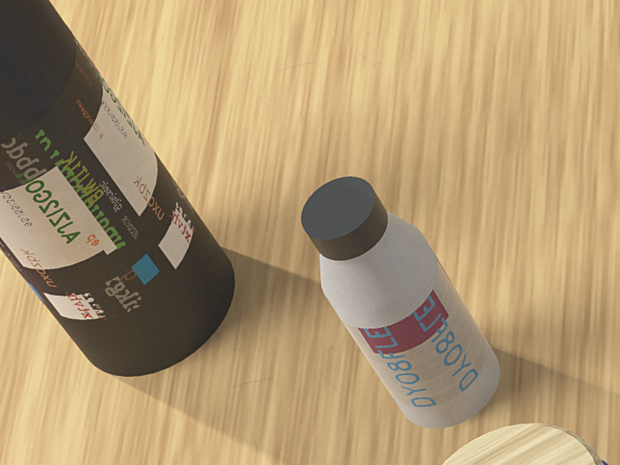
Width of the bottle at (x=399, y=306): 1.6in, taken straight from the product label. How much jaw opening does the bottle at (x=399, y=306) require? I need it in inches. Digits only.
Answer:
1.6
